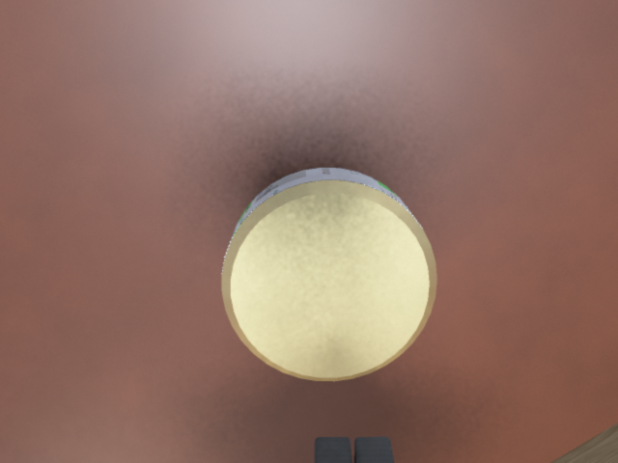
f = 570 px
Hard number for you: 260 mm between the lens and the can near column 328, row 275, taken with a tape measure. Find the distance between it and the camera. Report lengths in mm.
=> 260 mm.
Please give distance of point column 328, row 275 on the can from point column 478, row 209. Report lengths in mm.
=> 92 mm.
